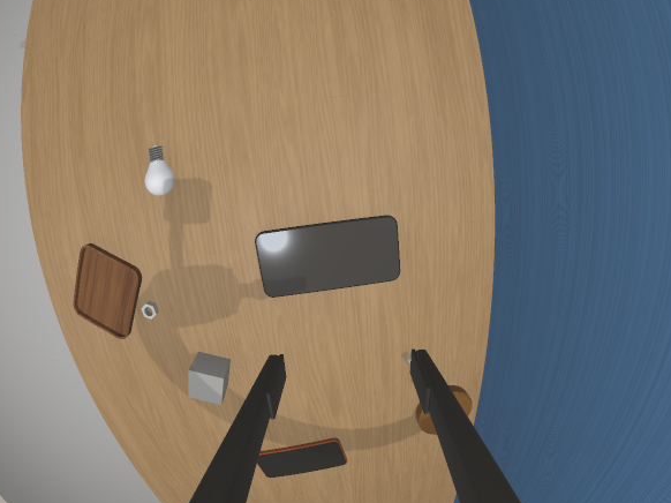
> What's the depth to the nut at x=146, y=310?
0.352 metres
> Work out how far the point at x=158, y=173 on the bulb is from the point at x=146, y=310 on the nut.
0.178 metres
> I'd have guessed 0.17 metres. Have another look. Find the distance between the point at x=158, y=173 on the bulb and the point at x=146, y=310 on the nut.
0.178 metres
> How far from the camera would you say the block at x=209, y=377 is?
0.337 metres
